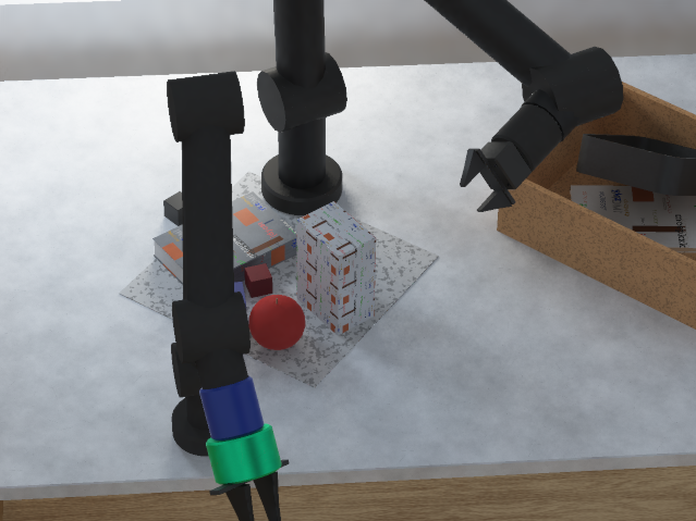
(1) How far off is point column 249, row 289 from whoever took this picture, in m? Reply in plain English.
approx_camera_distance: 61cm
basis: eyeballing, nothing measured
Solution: Point column 249, row 289 sits about 3.73 metres away.
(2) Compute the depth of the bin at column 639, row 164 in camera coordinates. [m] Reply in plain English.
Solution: Around 3.74 metres.
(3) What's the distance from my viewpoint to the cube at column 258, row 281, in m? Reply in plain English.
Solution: The camera is 3.72 metres from the cube at column 258, row 281.
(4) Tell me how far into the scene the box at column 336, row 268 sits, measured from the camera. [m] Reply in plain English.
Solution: It's about 3.59 metres away.
